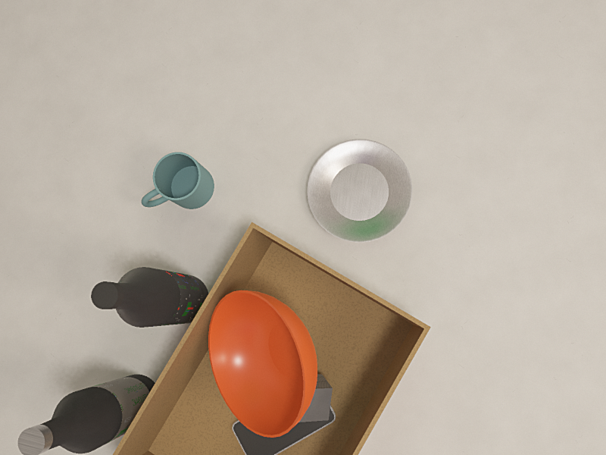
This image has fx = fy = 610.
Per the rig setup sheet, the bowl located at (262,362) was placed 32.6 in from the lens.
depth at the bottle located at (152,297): 28.7 in
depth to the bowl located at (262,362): 32.6 in
